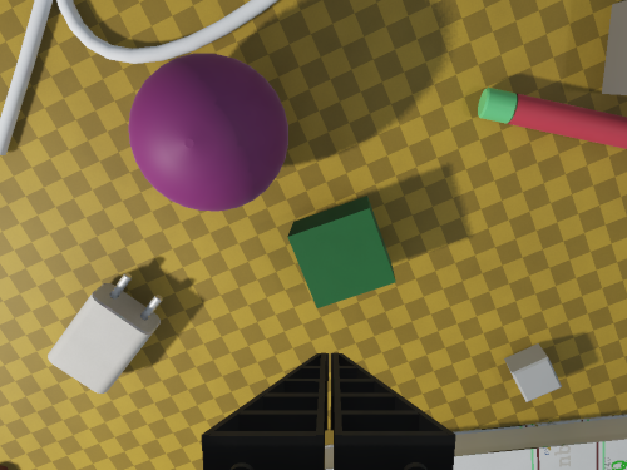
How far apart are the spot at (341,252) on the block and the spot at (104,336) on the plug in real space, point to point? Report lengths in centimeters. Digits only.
13.1
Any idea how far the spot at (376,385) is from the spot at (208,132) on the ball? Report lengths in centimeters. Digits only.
11.5
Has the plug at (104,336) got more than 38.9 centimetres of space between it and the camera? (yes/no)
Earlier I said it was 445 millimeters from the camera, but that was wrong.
No
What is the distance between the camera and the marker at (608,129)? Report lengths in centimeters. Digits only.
24.1
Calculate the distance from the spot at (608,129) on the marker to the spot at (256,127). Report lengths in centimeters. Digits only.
16.2
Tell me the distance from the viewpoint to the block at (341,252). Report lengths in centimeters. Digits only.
25.2
